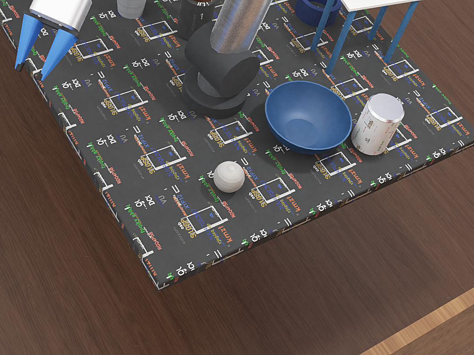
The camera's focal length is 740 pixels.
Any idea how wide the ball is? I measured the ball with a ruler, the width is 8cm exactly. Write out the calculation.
Actual size = 8.0 cm (from the question)
Answer: 8.0 cm
